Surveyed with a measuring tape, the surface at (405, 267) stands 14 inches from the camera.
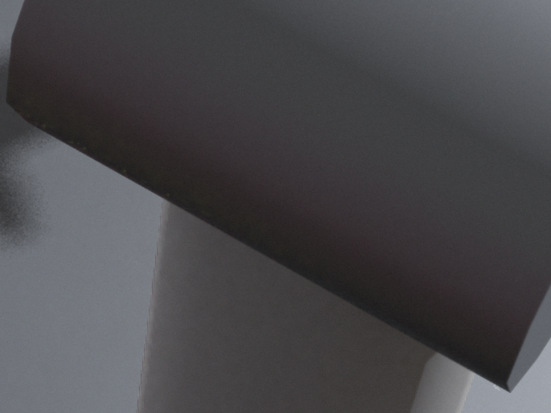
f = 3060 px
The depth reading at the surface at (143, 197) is 30 inches.
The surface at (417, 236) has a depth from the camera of 14 inches.
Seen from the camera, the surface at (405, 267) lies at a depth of 14 inches.
